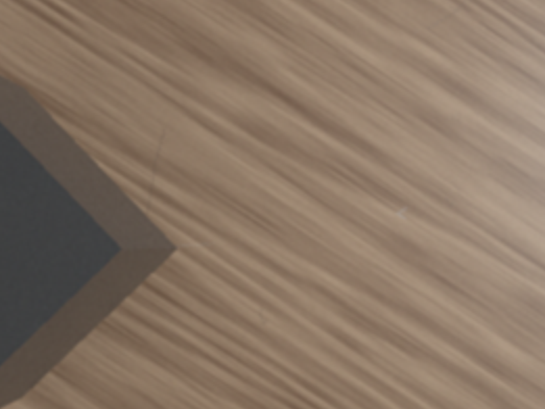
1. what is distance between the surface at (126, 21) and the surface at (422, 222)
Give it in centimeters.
Just about 8.5 cm.
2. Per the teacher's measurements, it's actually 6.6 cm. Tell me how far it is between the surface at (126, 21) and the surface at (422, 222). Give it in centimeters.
From what you told me, 6.6 cm.
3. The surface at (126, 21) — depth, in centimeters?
The camera is 15.5 cm from the surface at (126, 21).
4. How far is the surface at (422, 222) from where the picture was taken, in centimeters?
The camera is 14.9 cm from the surface at (422, 222).
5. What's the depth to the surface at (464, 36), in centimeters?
That's 15.1 cm.
